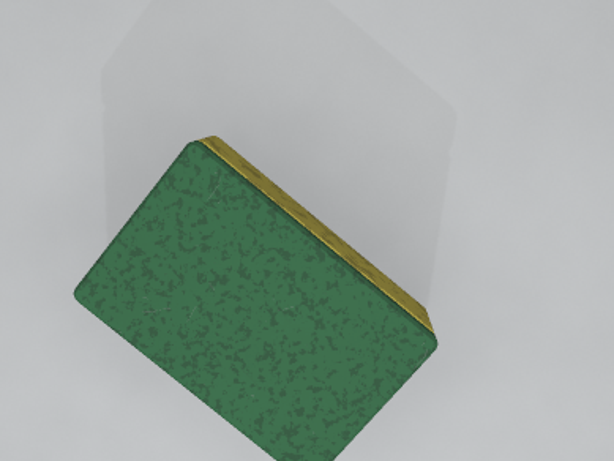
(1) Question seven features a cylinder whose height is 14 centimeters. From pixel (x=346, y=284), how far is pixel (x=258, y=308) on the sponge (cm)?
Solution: 2.6
